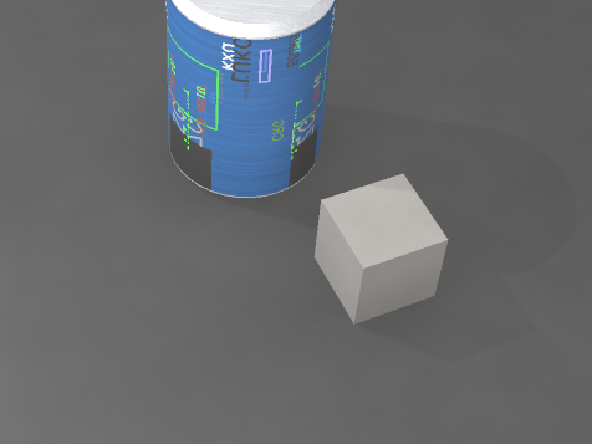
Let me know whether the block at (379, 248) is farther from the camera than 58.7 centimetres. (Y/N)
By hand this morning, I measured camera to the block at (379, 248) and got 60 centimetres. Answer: Y.
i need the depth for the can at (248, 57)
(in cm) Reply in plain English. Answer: The can at (248, 57) has a depth from the camera of 59.1 centimetres.
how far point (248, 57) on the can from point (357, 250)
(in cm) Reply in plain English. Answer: The distance from point (248, 57) on the can to point (357, 250) is 9.9 centimetres.
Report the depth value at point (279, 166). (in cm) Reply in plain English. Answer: Measured from the camera, point (279, 166) is 65.2 centimetres away.
